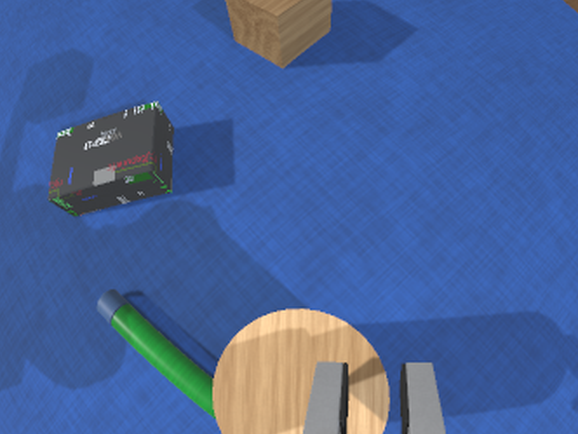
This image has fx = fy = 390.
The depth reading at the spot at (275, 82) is 245 millimetres.
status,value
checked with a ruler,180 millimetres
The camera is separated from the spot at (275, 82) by 180 millimetres.
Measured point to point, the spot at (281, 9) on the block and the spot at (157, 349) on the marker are 142 millimetres apart.
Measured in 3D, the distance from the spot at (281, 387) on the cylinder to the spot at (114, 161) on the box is 116 millimetres.
